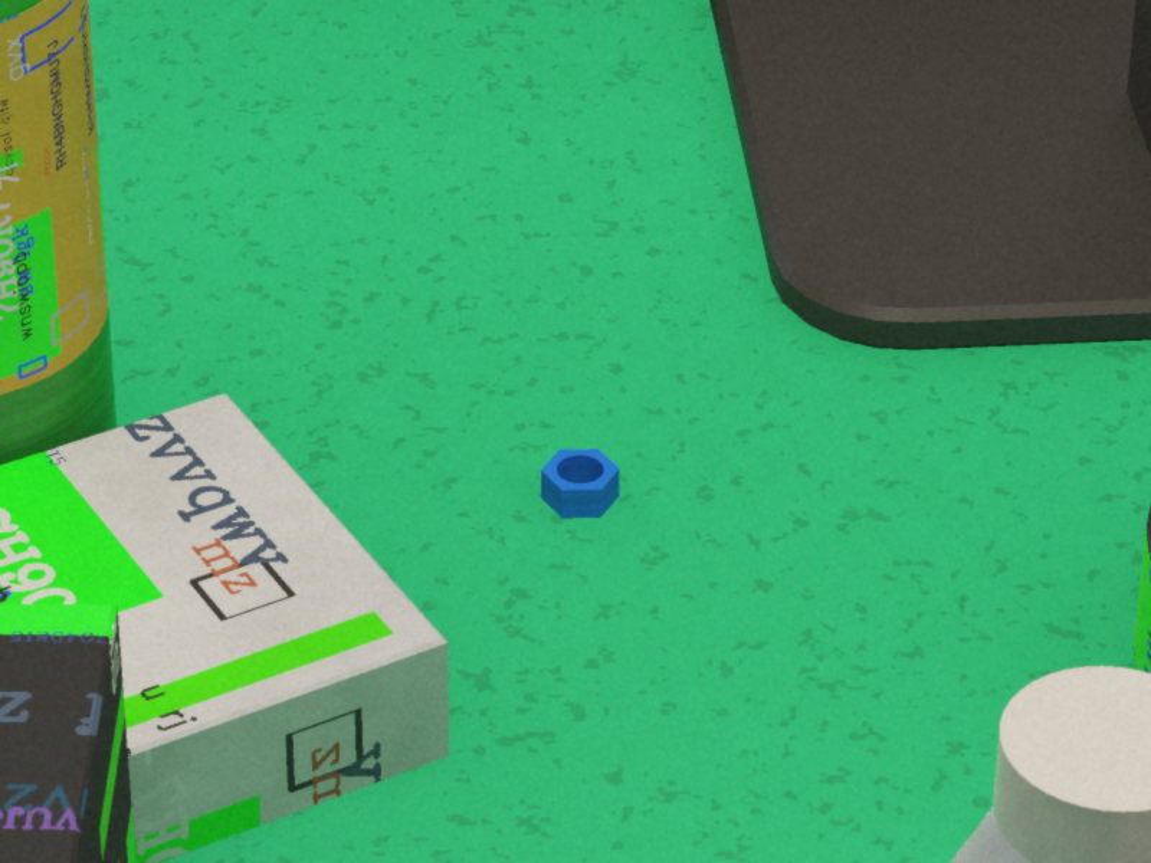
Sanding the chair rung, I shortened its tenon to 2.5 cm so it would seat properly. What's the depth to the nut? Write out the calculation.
Physical size ≈ 1.5 cm
Edge pixels: (541, 483), (619, 483)
Apparent size = 619 - 541 = 78 px
Focal length ≈ 4230 px
Depth = focal length × physical size / apparent size = 4230 × 1.5 / 78 = 81.3 cm
